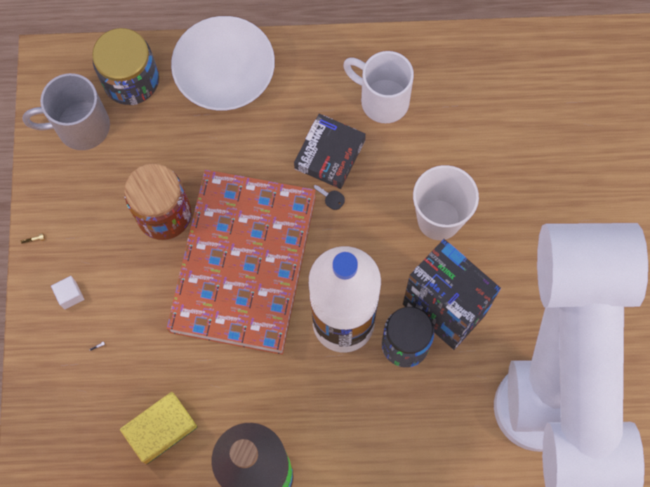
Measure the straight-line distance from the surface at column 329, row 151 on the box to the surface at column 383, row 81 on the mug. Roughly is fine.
15 cm
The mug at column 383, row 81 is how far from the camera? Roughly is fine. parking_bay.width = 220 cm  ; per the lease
171 cm
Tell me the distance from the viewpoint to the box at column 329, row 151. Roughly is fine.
165 cm
